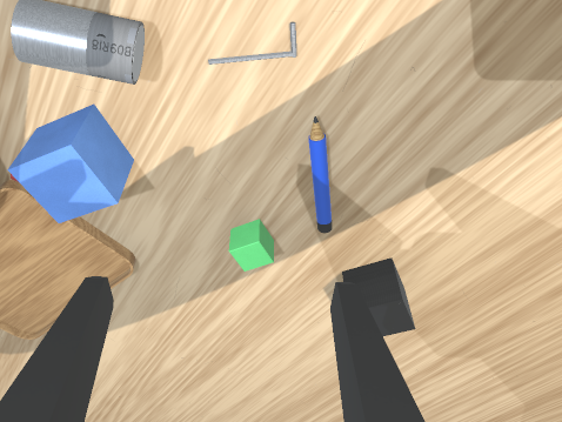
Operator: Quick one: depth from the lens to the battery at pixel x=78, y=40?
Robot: About 9.1 inches
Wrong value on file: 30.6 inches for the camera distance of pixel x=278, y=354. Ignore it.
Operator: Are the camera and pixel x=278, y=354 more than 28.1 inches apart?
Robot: No
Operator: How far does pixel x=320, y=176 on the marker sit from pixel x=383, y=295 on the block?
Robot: About 4.4 inches
